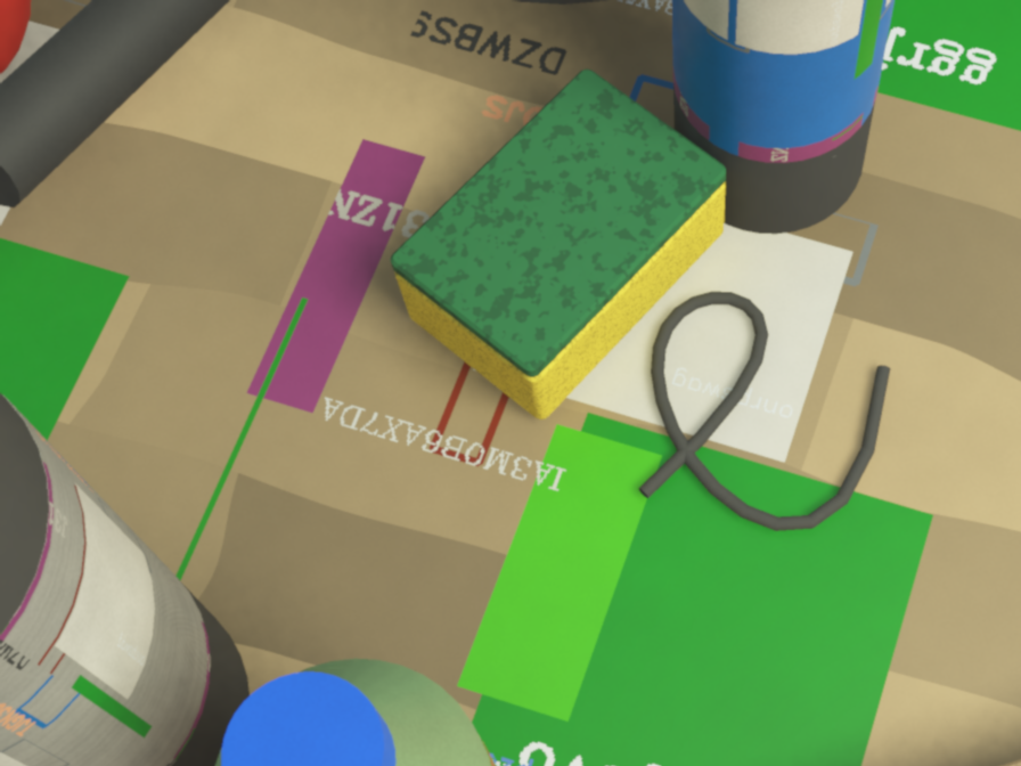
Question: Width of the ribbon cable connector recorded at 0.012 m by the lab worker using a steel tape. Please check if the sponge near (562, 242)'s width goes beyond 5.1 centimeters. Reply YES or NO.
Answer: YES

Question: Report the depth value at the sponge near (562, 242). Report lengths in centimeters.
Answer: 45.5 centimeters

